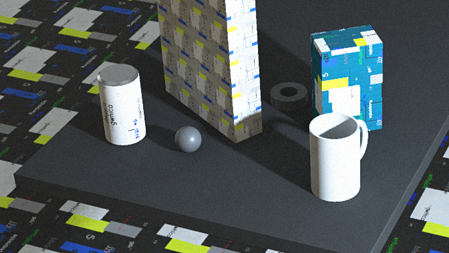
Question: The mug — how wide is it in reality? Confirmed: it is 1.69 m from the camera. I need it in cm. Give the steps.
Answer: Distance ≈ 169.0 cm (your figure)
Edge pixels: (310, 156), (361, 156)
Span in the image = 361 − 310 = 51 px
Focal length ≈ 1170 px
Physical span = distance × span in the image / focal length = 169.0 × 51 / 1170 = 7.4 cm
